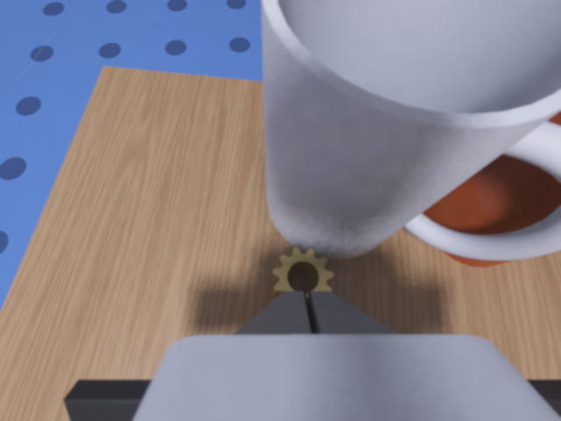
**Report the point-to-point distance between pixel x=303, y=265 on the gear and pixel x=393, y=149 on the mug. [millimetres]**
88mm.

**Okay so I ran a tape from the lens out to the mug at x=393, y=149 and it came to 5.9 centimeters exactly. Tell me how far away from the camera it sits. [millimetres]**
59mm.

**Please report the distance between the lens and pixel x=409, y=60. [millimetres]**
114mm.

